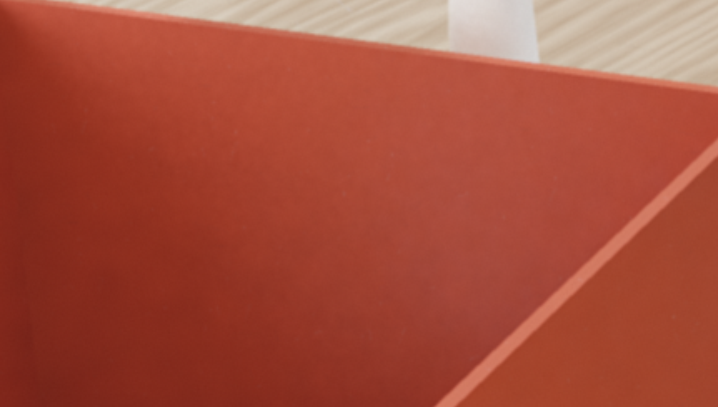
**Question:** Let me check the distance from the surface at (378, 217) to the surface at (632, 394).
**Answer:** 18.7 cm

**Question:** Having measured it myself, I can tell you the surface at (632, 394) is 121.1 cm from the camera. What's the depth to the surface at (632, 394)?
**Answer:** 121.1 cm

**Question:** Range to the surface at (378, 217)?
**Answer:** 137.4 cm

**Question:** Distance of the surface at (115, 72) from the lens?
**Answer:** 140.4 cm

